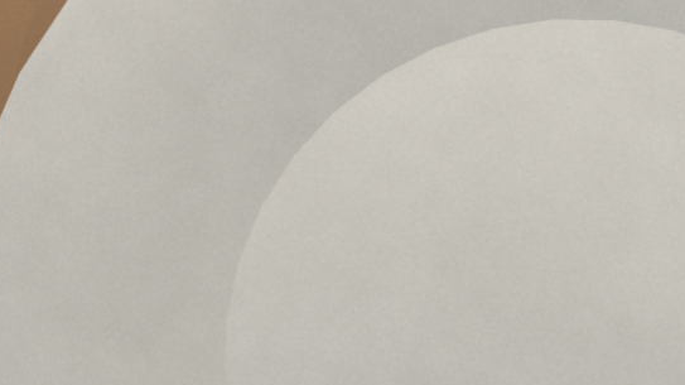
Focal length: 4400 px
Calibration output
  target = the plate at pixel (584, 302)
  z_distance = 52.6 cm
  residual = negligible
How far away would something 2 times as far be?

105.2 cm

